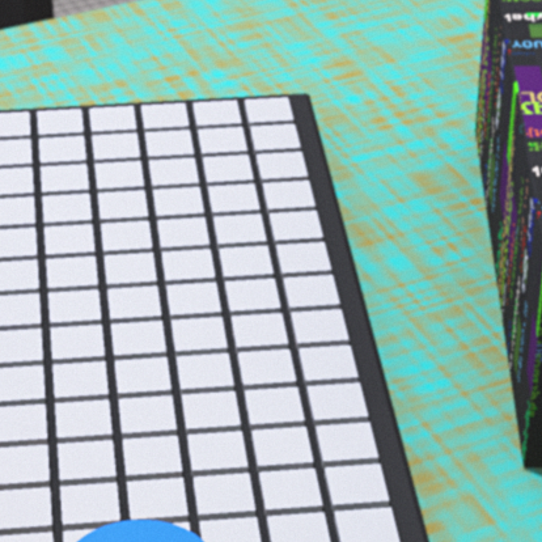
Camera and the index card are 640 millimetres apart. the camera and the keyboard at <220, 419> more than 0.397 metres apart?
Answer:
Yes
